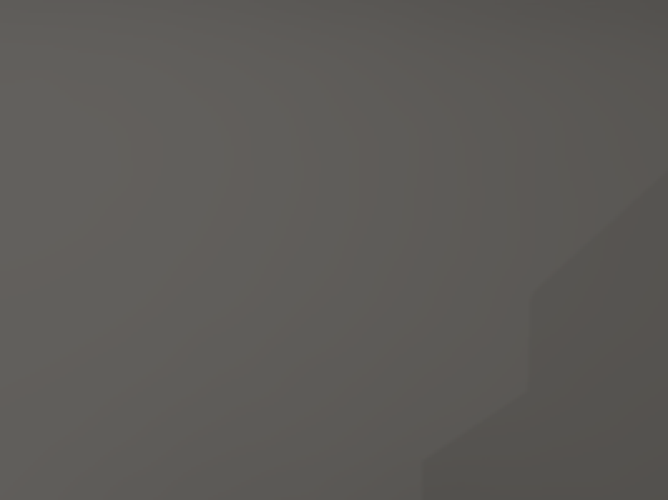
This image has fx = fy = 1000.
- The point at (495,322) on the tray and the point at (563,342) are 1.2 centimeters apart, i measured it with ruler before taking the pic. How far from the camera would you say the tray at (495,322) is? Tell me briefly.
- 16.7 centimeters from the camera.
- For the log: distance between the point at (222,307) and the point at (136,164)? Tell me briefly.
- Straight line: 2.7 centimeters.
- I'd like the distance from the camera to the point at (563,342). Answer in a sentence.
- That's 16.5 centimeters.
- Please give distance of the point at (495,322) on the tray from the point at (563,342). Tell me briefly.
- According to the information above, 1.2 centimeters.
